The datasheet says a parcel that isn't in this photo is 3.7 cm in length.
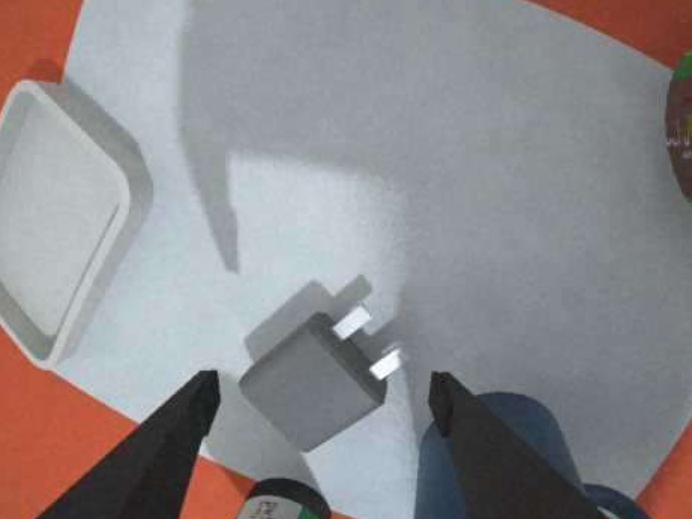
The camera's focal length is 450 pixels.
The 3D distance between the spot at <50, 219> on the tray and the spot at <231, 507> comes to 18.8 cm.
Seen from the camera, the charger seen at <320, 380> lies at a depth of 16.6 cm.
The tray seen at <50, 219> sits 19.8 cm from the camera.
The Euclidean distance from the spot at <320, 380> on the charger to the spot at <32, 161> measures 18.7 cm.
